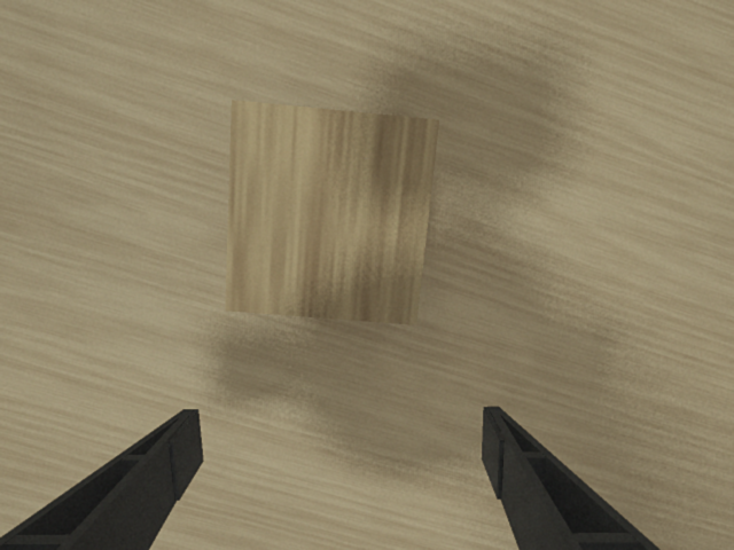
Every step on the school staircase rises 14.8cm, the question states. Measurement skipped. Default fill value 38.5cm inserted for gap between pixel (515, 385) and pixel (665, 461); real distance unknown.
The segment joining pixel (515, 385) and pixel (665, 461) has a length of 6.5cm.
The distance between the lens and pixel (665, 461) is 16.7cm.
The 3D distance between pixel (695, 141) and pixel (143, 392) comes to 20cm.
